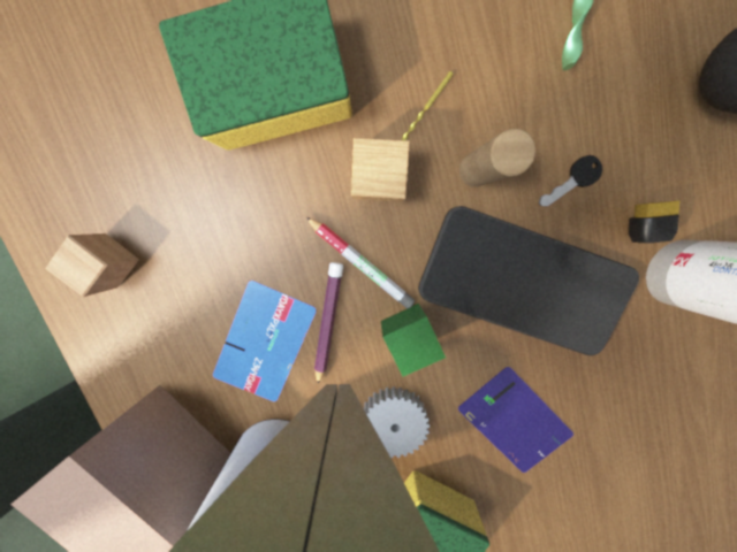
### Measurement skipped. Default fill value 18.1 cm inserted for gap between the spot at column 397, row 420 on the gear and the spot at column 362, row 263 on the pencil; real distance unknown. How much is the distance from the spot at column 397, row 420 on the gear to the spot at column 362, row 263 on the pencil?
12.2 cm

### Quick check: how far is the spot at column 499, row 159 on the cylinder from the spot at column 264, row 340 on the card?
19.9 cm

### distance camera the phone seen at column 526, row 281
21.1 cm

